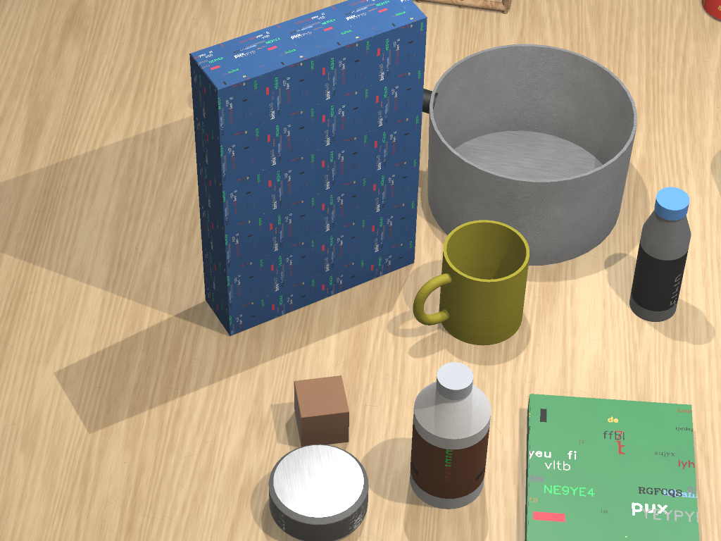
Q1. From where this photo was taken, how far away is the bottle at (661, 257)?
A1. Somewhere near 1.72m.

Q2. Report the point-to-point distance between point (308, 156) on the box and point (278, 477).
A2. roughly 0.28m

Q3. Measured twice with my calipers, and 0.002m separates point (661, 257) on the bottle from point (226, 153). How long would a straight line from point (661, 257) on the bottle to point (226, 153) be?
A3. Roughly 0.42m. The 0.002m figure must have the wrong number or unit.

